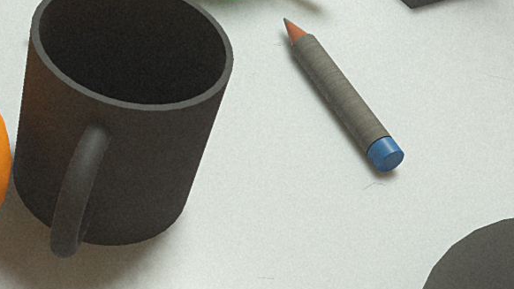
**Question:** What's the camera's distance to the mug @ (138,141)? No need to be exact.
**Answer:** 0.32 m

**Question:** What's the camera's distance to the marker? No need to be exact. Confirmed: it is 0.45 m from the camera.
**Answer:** 0.45 m

